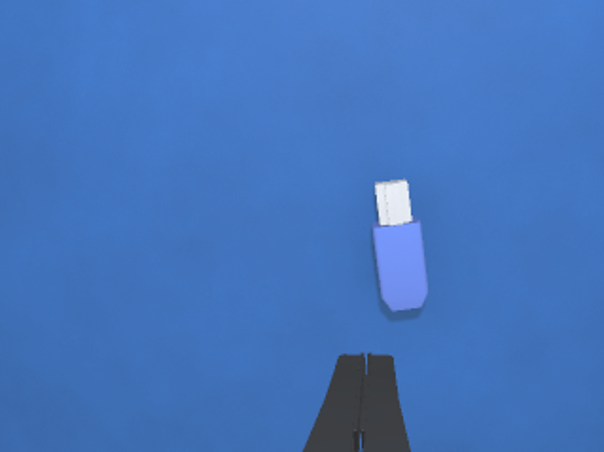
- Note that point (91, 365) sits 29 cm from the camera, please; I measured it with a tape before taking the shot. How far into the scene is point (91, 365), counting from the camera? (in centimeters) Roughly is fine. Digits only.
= 29
